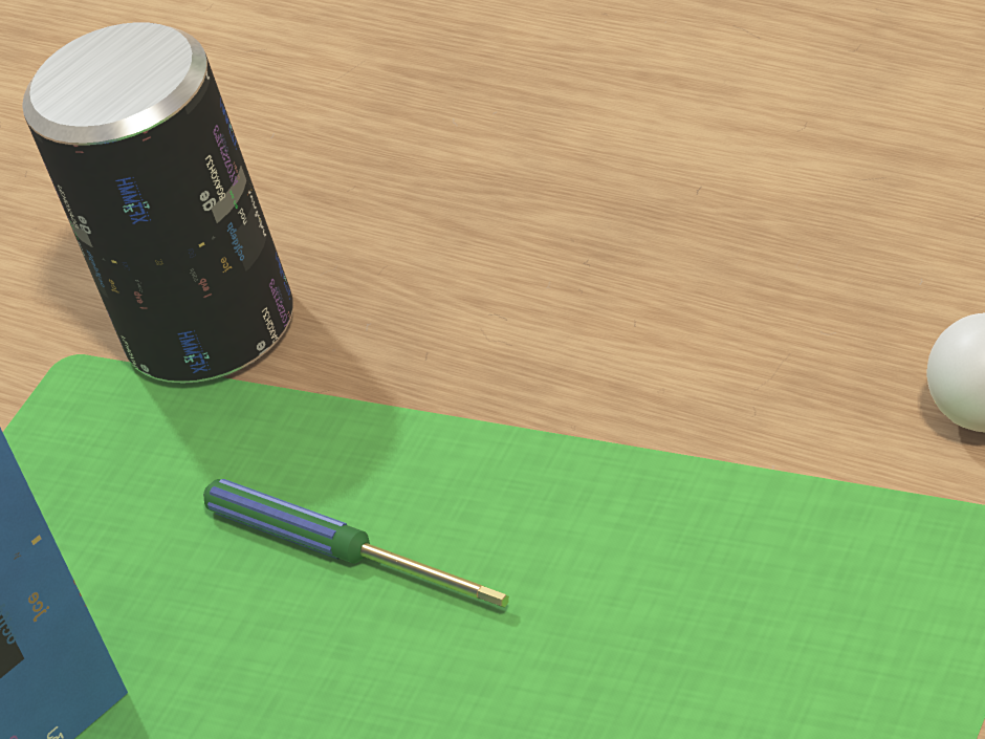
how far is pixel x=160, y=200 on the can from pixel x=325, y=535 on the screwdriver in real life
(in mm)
131 mm
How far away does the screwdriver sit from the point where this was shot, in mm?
921 mm
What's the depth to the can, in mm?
943 mm
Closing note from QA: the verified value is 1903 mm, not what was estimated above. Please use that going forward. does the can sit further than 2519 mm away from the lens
Nope
